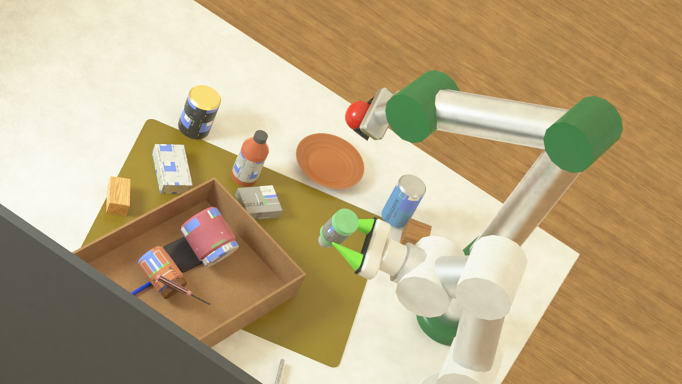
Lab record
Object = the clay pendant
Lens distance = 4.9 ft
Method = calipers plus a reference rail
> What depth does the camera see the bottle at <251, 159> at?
11 ft, roughly.
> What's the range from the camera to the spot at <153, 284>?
Roughly 10.3 ft from the viewpoint.
